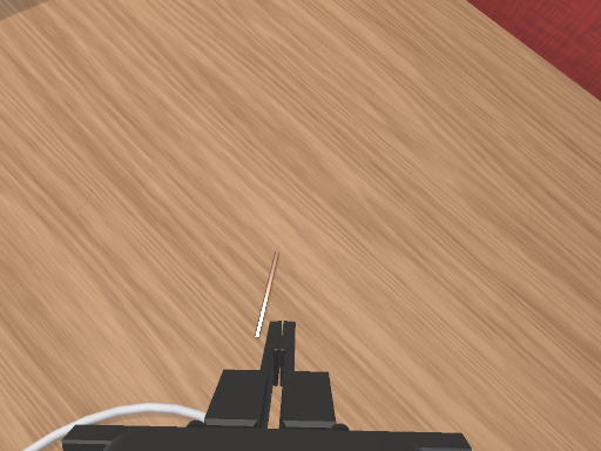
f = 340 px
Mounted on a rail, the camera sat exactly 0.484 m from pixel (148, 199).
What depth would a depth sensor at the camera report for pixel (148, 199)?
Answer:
0.484 m.
